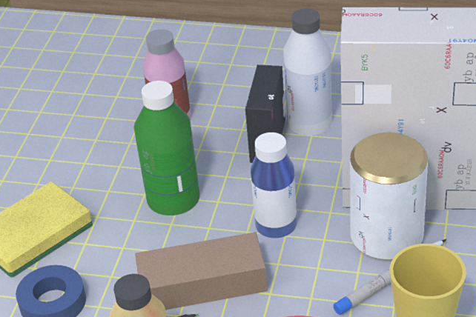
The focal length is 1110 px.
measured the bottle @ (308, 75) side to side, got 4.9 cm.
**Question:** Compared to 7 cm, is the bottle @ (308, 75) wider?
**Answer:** No.

